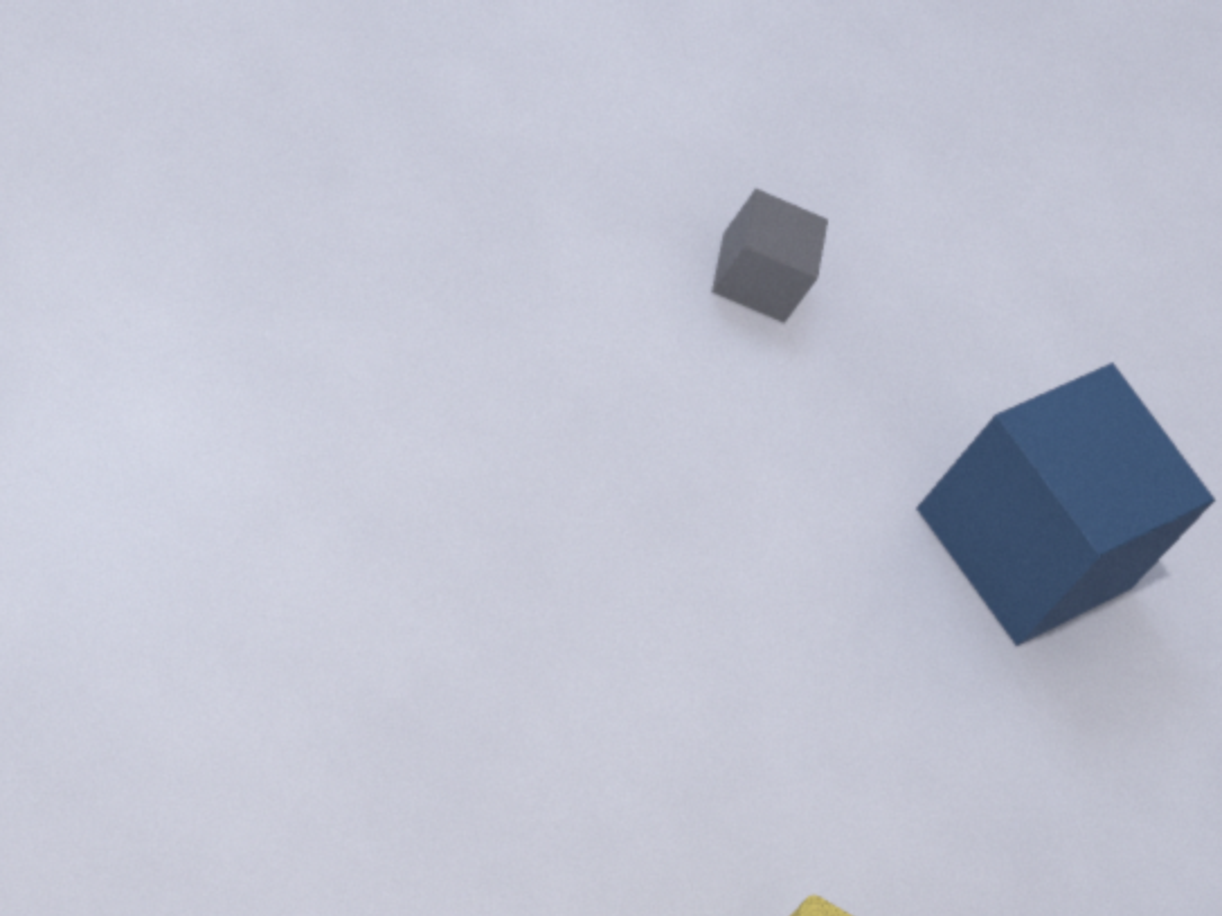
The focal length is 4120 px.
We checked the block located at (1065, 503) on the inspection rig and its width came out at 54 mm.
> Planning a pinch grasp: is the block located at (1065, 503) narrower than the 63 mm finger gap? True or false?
True.
